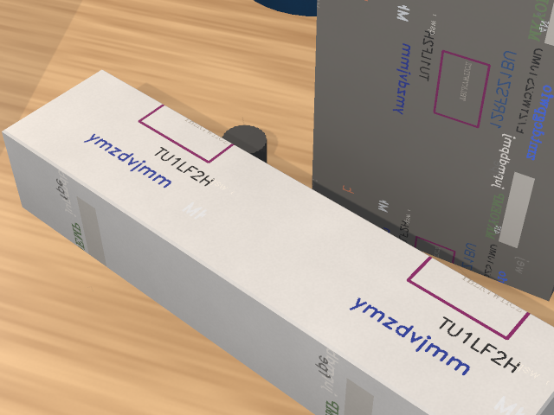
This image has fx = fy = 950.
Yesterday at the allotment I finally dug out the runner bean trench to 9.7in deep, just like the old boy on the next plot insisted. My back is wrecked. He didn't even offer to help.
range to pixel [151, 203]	12in
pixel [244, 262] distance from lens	11.3in
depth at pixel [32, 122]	13.2in
